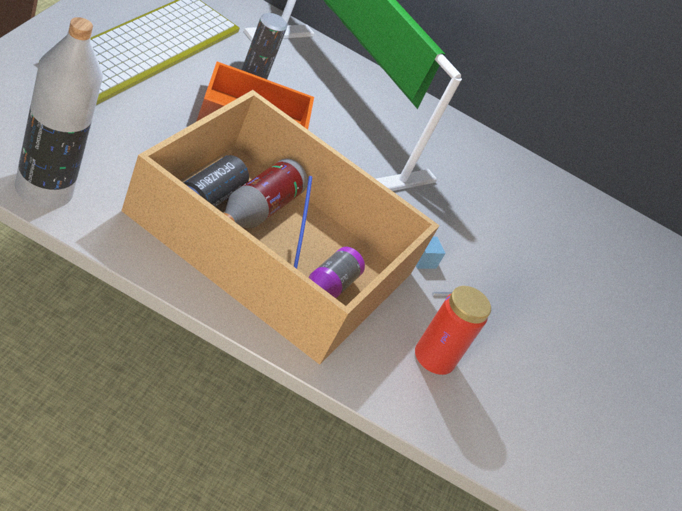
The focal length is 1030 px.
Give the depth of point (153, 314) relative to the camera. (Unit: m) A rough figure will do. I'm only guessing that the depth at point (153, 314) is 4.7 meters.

roughly 2.6 meters

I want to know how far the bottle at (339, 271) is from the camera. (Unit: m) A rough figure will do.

roughly 1.6 meters

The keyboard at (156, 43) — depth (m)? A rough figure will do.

roughly 1.9 meters

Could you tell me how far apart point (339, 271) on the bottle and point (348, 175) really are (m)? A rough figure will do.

roughly 0.2 meters

